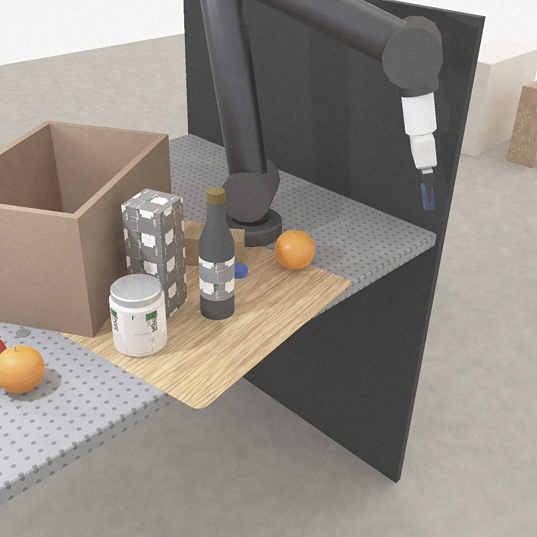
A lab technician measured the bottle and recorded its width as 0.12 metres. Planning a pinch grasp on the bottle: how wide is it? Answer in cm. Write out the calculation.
Physical size ≈ 12.0 cm (given)
There's nothing to calculate: the width is 12.0 cm.
